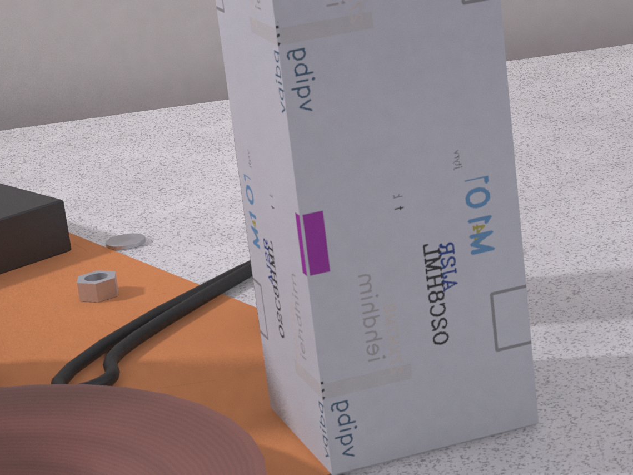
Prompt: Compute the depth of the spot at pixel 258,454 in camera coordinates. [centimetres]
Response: ~57.8 centimetres

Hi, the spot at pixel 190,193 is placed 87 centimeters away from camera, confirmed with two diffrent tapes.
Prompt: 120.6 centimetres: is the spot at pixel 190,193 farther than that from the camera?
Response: nope

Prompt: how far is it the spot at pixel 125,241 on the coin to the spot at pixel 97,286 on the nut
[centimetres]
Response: ~7.2 centimetres

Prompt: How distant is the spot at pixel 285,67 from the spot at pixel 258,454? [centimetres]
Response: ~10.9 centimetres

